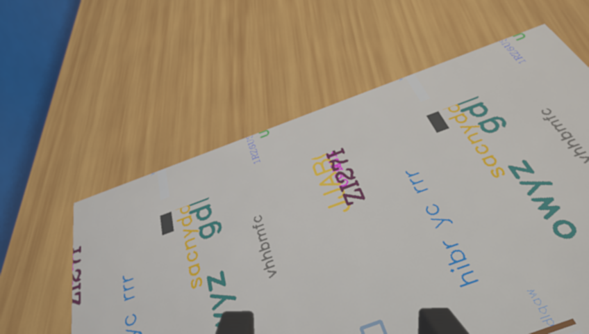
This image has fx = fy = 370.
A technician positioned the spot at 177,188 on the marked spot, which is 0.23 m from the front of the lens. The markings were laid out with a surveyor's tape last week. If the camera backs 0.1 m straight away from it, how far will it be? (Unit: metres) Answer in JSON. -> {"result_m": 0.33}
